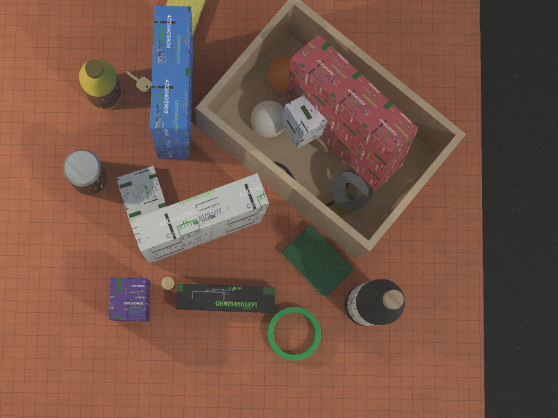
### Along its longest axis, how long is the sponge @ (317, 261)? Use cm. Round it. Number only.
11

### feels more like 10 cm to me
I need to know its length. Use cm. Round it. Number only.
11

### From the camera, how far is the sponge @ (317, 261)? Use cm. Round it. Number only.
195

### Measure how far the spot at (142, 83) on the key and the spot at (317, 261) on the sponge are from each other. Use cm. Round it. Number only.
46

